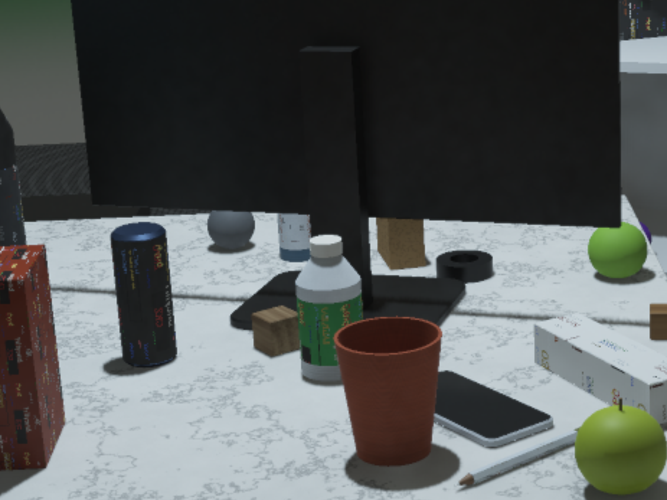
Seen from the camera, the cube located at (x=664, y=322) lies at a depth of 1.57 m.
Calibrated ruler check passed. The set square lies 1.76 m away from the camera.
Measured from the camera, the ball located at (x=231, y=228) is 1.92 m away.
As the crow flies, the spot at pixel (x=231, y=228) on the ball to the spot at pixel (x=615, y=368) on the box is 0.64 m.
